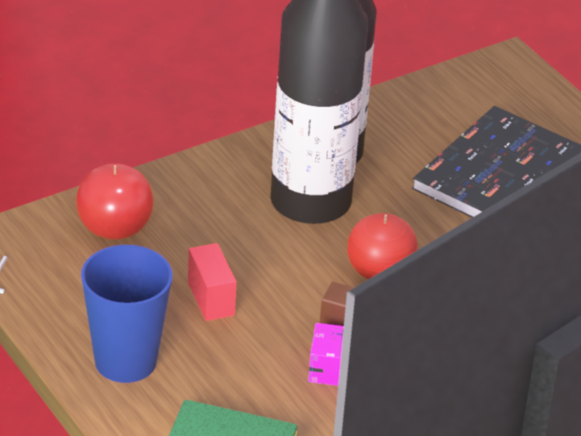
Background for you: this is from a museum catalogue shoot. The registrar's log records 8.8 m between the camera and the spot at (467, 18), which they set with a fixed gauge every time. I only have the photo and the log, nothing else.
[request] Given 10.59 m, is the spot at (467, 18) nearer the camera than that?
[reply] yep
